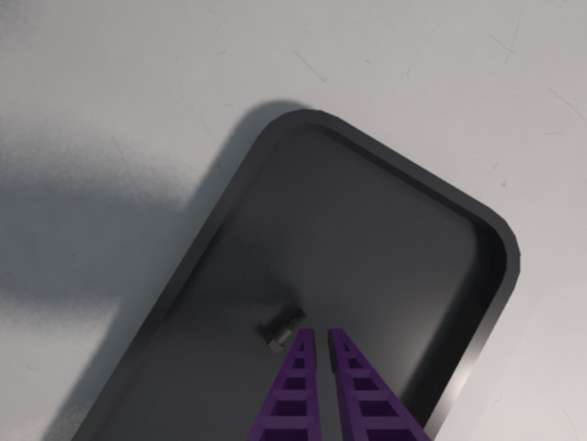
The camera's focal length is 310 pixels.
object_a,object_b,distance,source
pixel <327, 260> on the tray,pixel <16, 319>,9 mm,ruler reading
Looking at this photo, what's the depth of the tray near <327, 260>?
Its depth is about 140 mm.
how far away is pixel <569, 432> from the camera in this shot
I'd estimate 143 mm.
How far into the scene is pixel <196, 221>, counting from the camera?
It's about 142 mm away.
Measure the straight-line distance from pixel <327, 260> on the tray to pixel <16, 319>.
About 141 mm, going by the photo. Is 9 mm a typo?
